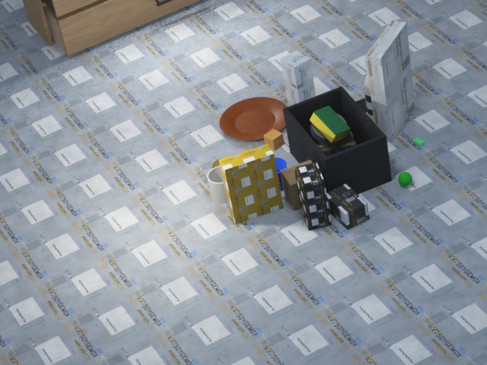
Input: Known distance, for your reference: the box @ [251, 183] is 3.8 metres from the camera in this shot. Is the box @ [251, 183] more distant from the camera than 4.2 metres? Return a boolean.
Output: false
